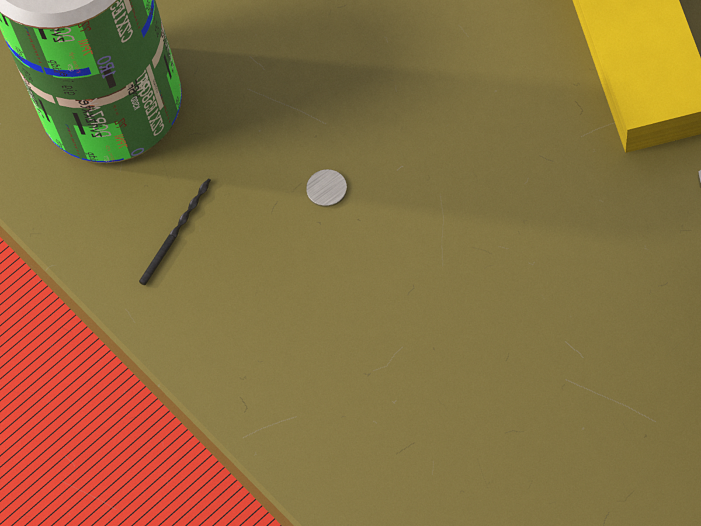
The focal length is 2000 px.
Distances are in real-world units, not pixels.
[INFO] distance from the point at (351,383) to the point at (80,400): 1055 mm
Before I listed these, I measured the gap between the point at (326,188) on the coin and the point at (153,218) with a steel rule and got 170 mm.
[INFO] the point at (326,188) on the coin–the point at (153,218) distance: 170 mm
